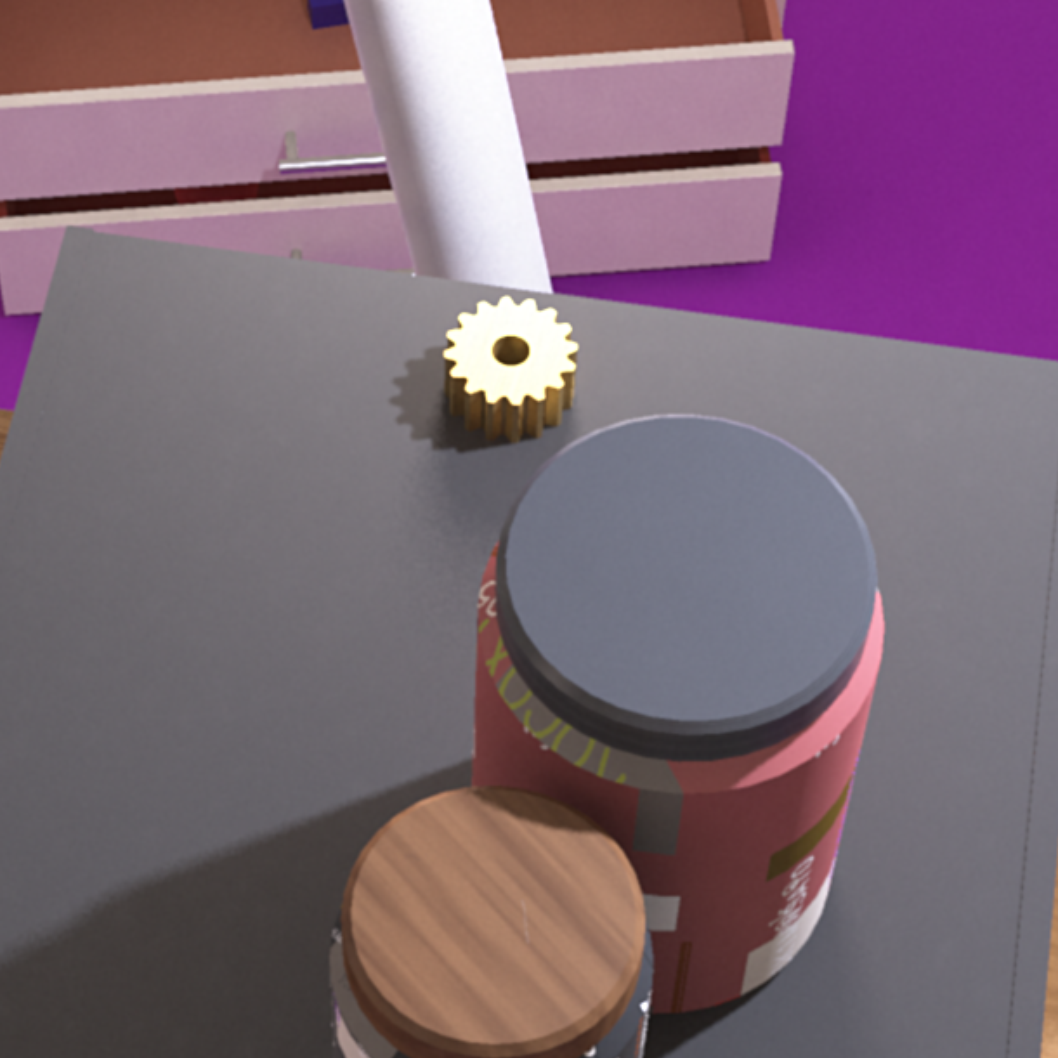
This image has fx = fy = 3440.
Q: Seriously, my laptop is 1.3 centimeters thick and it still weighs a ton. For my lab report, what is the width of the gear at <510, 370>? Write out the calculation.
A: Distance ≈ 86.7 cm
Endpoints: (445, 366), (575, 375)
Size in pixels = √((575 − 445)² + (375 − 366)²) = 130 px
Real size = distance × size in pixels ÷ focal length = 86.7 × 130 ÷ 3440 = 3.3 cm
